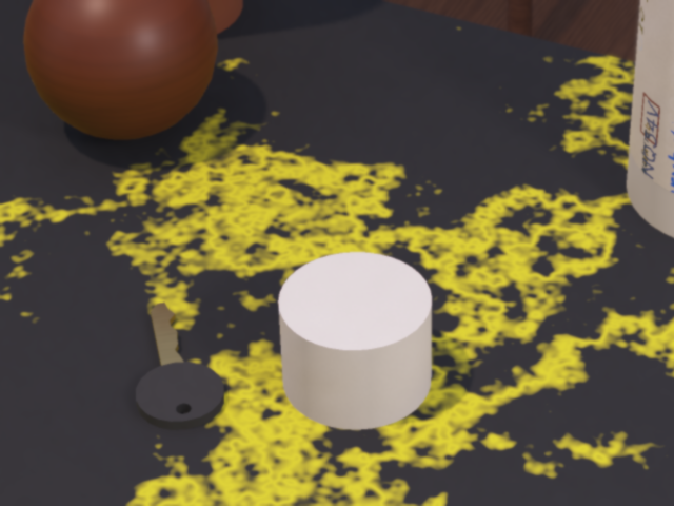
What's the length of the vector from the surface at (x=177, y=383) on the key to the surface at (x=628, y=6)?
Measured point to point, the surface at (x=177, y=383) on the key and the surface at (x=628, y=6) are 77.7 inches apart.
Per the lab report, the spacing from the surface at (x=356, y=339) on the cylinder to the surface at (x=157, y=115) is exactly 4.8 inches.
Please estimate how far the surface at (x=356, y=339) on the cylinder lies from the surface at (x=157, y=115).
The direct distance between the surface at (x=356, y=339) on the cylinder and the surface at (x=157, y=115) works out to 4.8 inches.
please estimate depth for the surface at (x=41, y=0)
Relative to the camera, the surface at (x=41, y=0) sits at a depth of 23.5 inches.
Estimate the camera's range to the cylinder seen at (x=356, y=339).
The range from the camera to the cylinder seen at (x=356, y=339) is 20 inches.
